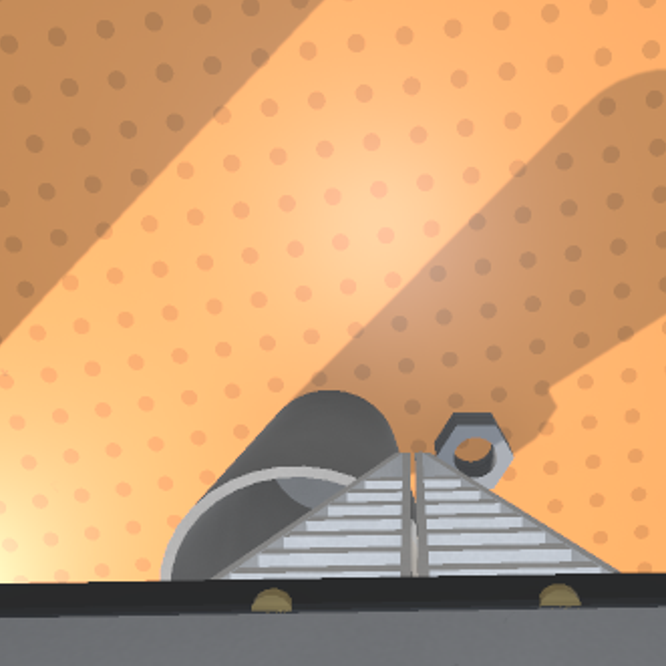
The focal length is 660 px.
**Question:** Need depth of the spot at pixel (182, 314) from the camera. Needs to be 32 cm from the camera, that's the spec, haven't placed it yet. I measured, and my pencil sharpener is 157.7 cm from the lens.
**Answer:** roughly 25.7 cm

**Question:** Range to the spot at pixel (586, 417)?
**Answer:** roughly 25.3 cm

